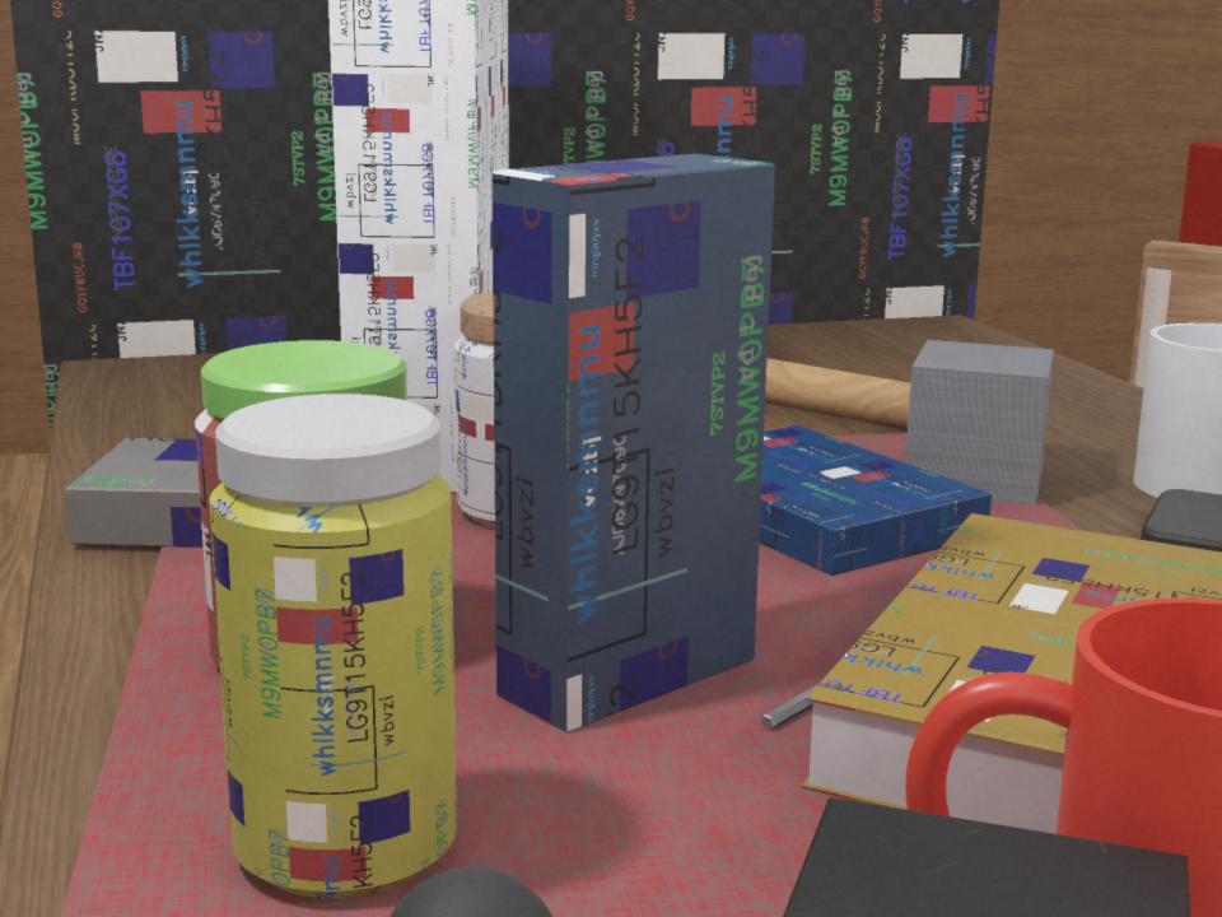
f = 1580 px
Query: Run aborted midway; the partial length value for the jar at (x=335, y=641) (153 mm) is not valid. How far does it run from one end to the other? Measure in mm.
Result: 134
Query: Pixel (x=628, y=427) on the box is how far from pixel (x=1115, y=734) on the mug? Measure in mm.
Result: 202
